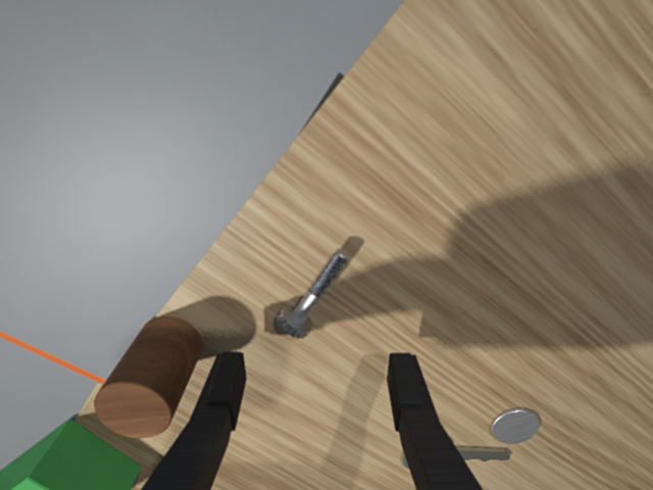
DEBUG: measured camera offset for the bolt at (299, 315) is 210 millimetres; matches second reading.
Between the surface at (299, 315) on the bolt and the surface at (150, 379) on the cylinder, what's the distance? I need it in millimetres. about 75 millimetres
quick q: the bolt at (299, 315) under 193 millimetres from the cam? no
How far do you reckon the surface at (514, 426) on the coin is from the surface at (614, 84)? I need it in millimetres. about 201 millimetres
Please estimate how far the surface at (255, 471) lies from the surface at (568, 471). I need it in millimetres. about 215 millimetres
